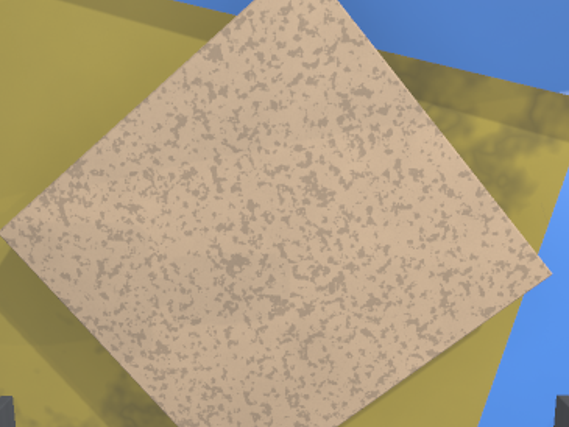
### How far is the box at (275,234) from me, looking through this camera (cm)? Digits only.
20.6

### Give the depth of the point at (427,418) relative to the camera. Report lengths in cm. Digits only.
25

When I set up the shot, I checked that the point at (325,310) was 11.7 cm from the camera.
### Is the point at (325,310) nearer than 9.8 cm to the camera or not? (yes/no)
no

